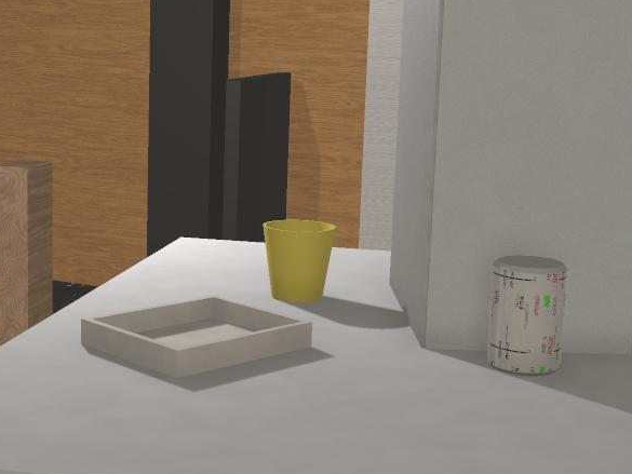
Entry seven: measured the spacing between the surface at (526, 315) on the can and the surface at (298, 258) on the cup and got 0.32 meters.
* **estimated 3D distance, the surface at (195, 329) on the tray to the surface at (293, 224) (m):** 0.24
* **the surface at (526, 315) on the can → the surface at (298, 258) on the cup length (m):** 0.32
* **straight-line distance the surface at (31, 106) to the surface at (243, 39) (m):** 0.93
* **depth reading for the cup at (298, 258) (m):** 1.27
